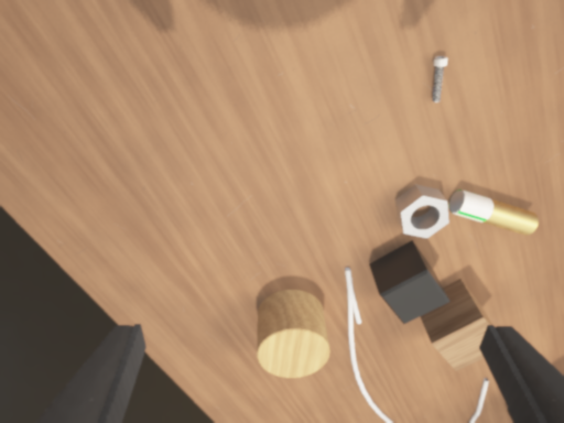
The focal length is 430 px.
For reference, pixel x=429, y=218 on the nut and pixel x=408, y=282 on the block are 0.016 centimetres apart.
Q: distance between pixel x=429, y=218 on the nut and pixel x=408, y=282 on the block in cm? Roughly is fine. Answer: I think there's been a mix-up: it looks like 4 centimetres, not 0.016 centimetres.
